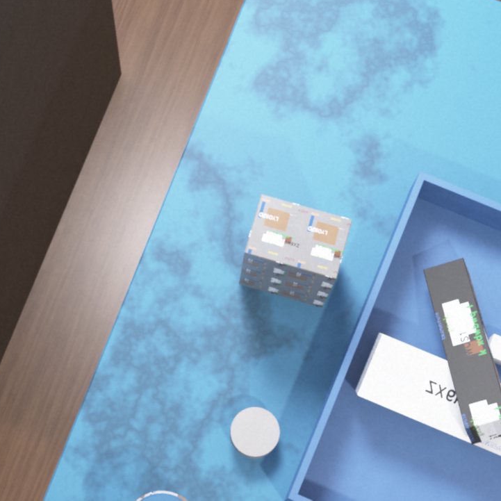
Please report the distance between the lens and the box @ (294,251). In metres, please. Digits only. 1.52
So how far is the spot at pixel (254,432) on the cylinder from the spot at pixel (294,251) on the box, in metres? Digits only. 0.22
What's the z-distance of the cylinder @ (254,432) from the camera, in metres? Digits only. 1.62
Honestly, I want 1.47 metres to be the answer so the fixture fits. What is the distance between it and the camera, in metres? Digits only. 1.62
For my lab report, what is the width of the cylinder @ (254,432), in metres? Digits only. 0.05
